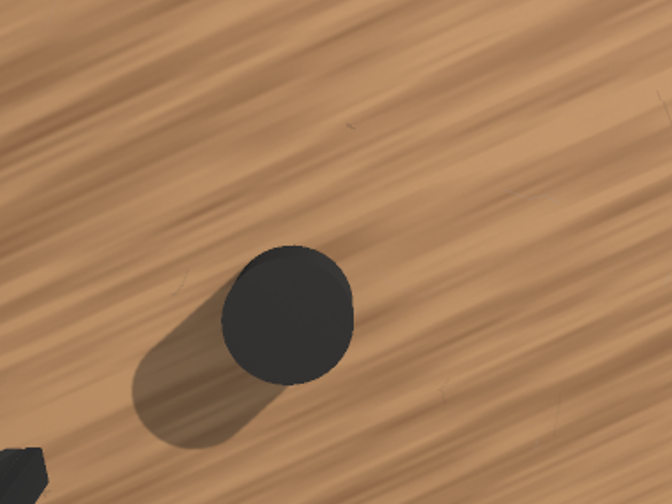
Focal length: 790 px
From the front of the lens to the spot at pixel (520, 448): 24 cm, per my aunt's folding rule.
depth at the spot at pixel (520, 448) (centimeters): 24
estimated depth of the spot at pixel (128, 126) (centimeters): 22.3
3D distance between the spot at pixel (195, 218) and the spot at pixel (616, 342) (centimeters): 13
